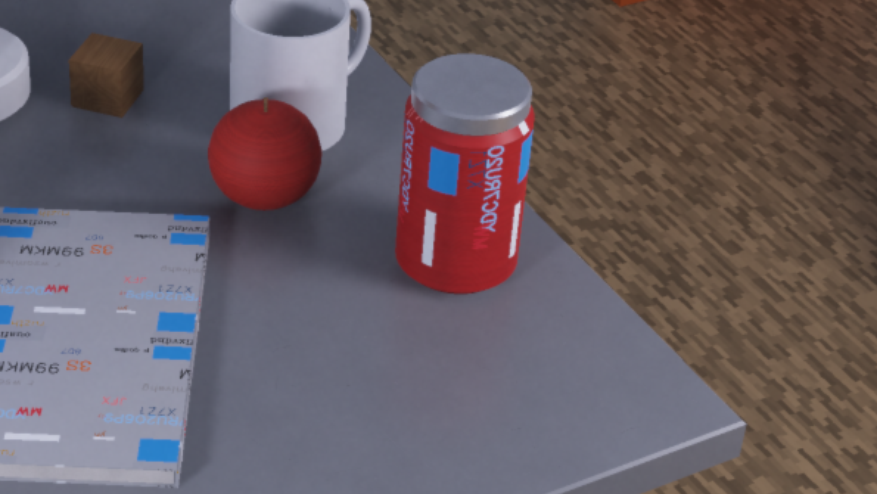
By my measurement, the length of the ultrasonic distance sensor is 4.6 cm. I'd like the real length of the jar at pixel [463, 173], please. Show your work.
Depth ~ 117.5 cm
Edge pixels: (453, 293), (474, 55)
Size in pixels = sqrt((474 - 453)**2 + (293 - 55)**2) = 239 px
Focal length ~ 1890 px
Real size = depth * size in pixels / focal length = 117.5 * 239 / 1890 = 14.9 cm
